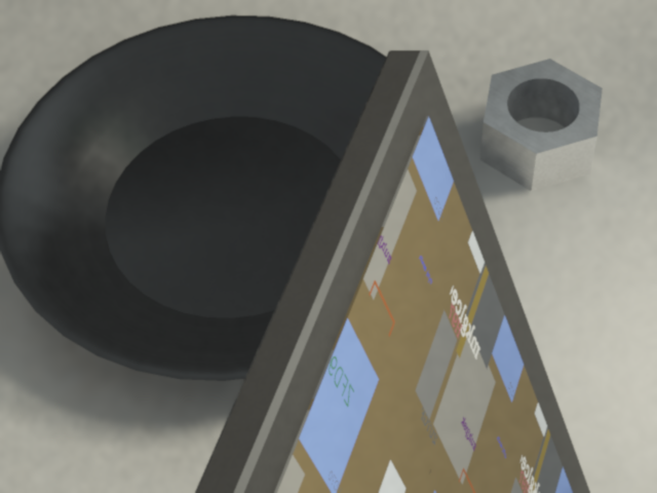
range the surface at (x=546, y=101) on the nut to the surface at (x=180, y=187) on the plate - 13.3cm.
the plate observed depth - 50.1cm.
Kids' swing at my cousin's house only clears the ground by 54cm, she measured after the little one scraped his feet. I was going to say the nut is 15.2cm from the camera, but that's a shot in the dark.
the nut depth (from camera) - 51.3cm.
